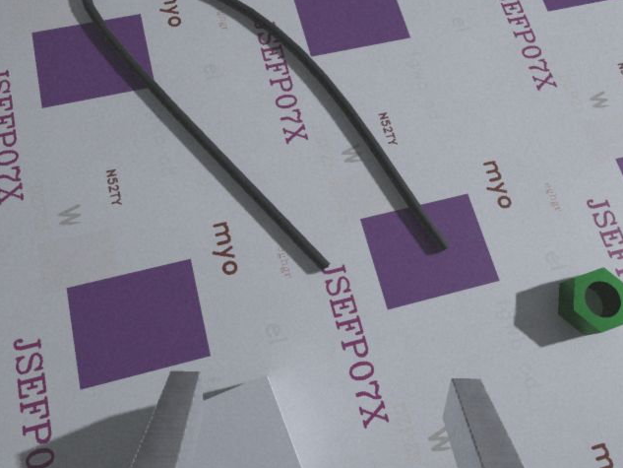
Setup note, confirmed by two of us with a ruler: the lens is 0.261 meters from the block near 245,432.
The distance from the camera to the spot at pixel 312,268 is 0.341 meters.
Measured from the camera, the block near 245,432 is 0.261 meters away.
